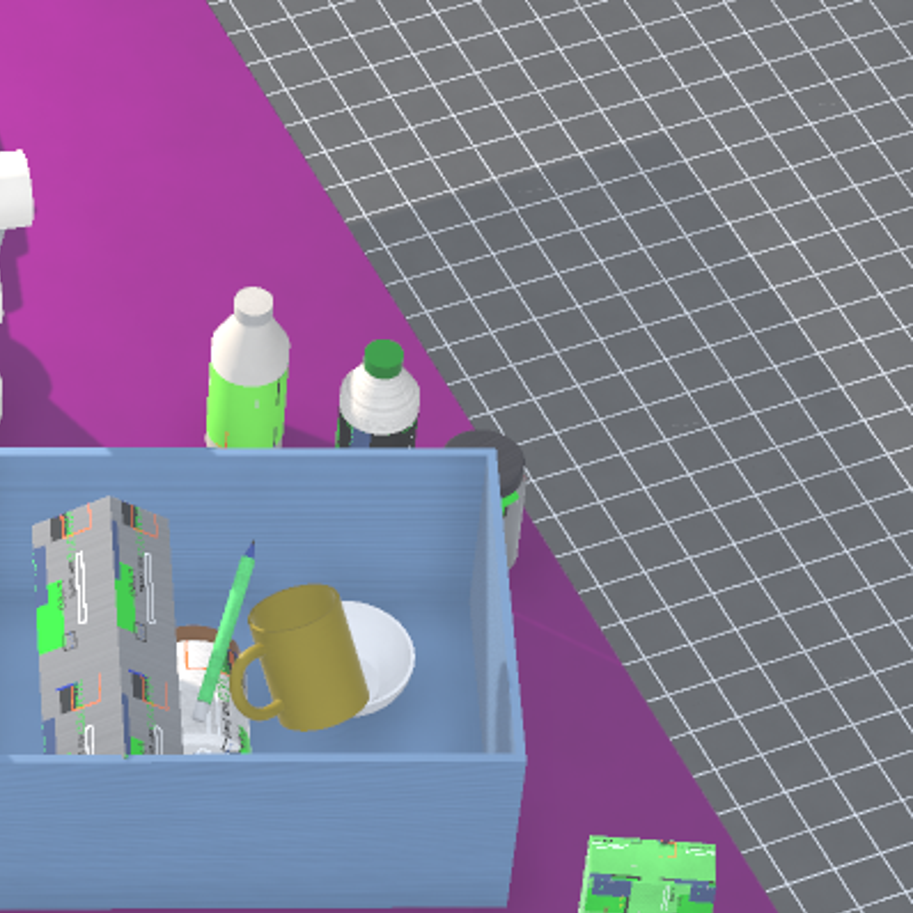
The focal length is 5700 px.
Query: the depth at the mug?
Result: 4.16 meters
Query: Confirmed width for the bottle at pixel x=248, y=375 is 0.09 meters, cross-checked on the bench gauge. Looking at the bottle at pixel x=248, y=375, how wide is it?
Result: 0.09 meters
